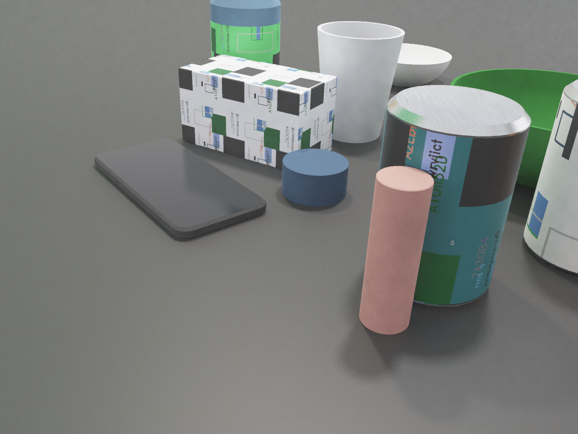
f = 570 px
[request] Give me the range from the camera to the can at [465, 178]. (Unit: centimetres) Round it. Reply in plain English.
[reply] Relative to the camera, the can at [465, 178] sits at a depth of 28 cm.
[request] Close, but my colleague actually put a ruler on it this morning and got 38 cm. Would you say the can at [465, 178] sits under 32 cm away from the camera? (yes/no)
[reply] no
